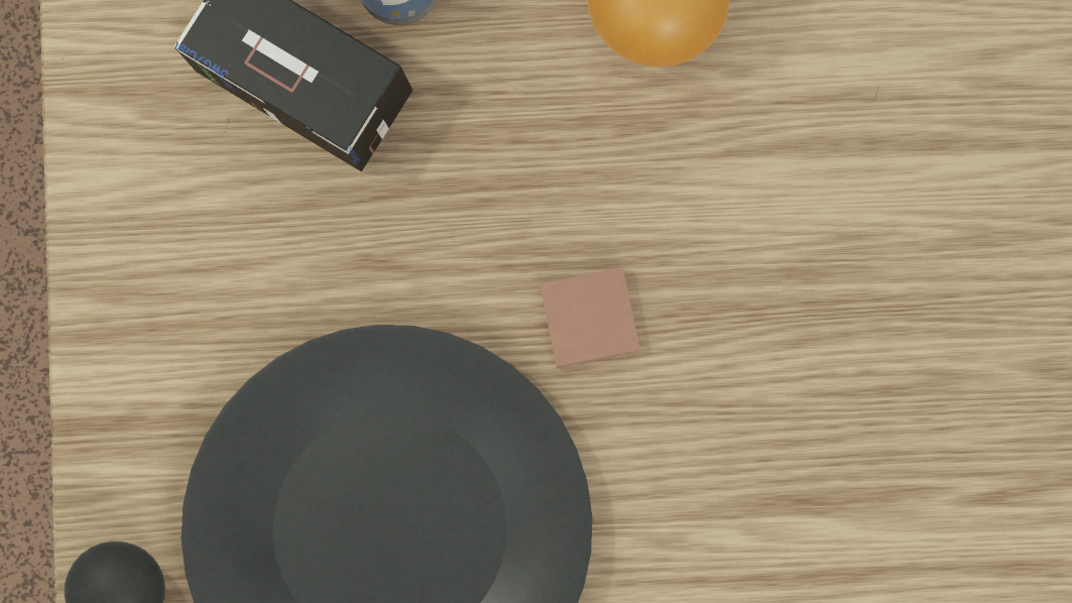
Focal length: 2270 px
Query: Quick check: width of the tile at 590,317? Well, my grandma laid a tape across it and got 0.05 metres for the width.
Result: 0.05 metres
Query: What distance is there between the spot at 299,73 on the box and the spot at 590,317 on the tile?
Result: About 0.22 metres
